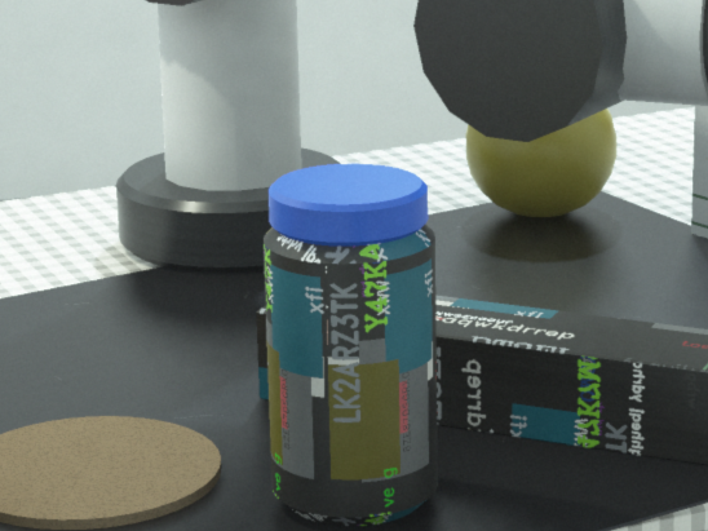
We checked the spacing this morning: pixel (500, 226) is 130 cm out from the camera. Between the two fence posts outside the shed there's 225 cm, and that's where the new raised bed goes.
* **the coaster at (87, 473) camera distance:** 97 cm
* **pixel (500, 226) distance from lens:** 130 cm
